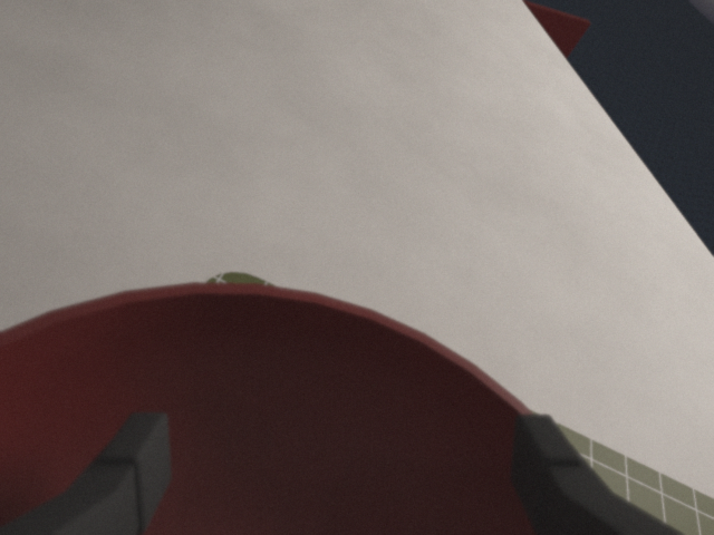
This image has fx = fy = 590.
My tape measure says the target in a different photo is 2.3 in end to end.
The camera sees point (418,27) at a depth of 14.8 in.
